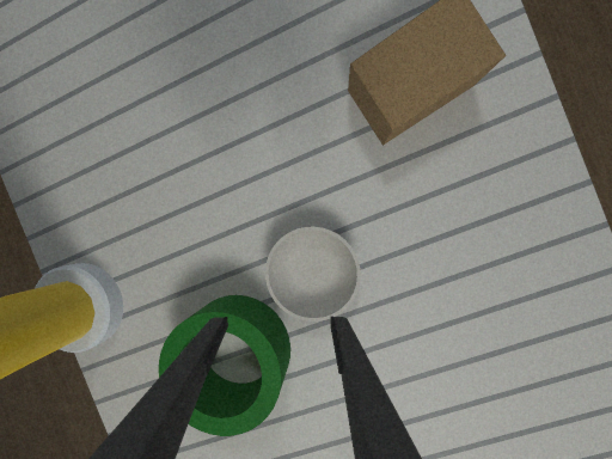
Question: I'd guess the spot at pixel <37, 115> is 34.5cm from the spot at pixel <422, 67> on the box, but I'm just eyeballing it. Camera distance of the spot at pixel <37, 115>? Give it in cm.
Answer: 28.7cm.

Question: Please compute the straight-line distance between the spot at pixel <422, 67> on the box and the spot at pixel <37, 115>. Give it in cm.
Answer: 38cm.

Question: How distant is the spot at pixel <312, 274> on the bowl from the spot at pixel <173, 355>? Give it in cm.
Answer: 13.9cm.

